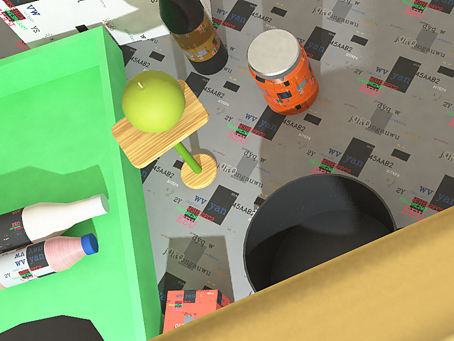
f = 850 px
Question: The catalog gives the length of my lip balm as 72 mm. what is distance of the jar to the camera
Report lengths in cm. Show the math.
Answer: Physical size ≈ 13.4 cm
Endpoints: (263, 32), (302, 111)
Size in the image = √((302 − 263)² + (111 − 32)²) = 88 px
Depth = focal length × physical size / size in the image = 850 × 13.4 / 88 = 129.4 cm
